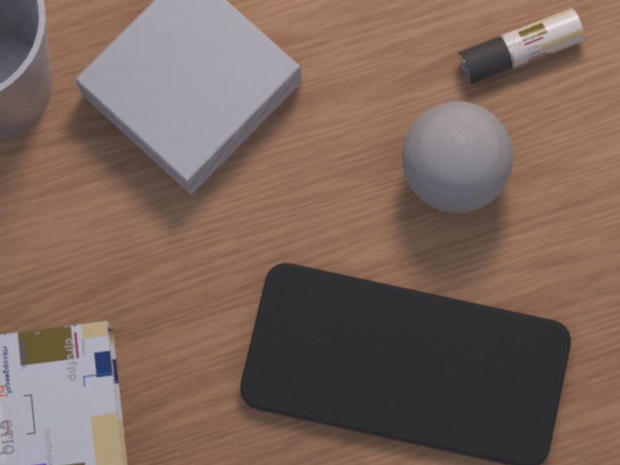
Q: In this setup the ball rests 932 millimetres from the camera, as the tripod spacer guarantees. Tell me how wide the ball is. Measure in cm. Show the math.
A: Depth = 93.2 cm, as given
Edges: (402, 157), (512, 157)
Size in the image = 512 − 402 = 110 px
Focal length ≈ 1880 px
Physical size = depth × size in the image ÷ focal length = 93.2 × 110 ÷ 1880 = 5.5 cm
